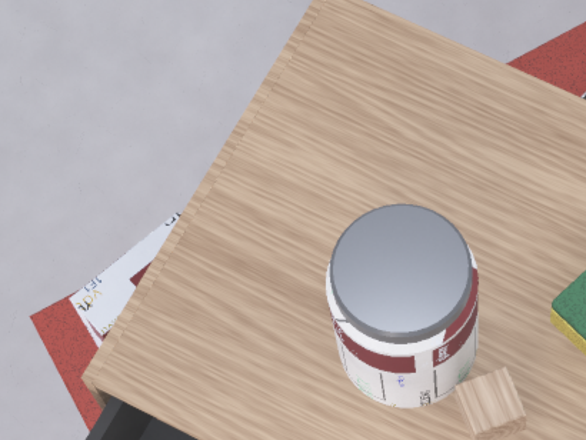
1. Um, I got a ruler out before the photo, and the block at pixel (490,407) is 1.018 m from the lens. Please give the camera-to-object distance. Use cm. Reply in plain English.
The z-distance from the camera to the block at pixel (490,407) is 101.8 cm.
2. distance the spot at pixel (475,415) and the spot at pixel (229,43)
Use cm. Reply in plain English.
Between the spot at pixel (475,415) and the spot at pixel (229,43), the distance is 123.4 cm.
